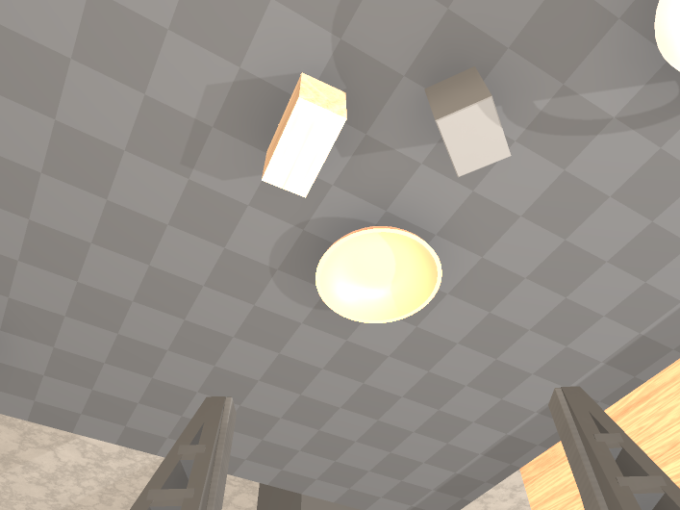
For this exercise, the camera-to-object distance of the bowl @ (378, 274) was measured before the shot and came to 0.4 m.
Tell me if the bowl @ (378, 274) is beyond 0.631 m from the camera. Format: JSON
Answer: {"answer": false}
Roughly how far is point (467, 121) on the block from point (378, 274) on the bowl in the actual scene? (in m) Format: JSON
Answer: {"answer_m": 0.15}
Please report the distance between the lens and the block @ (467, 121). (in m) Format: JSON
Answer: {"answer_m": 0.282}
